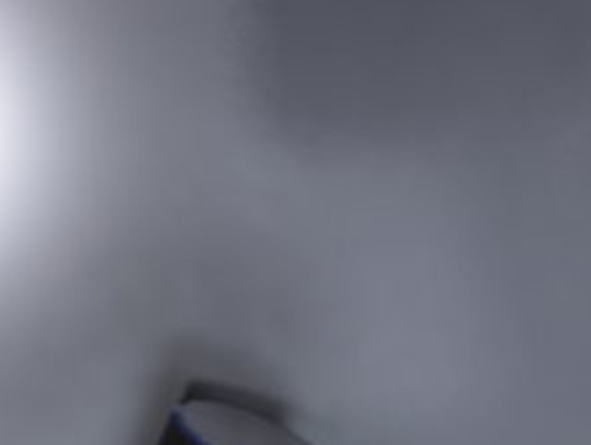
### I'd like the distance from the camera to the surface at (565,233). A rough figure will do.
Around 7 inches.

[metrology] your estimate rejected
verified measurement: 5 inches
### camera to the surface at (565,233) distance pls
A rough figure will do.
5 inches.

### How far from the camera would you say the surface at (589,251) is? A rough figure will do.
Around 5 inches.

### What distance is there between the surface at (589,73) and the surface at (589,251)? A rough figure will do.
Around 1 inch.

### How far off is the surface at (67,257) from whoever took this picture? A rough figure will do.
Around 4 inches.

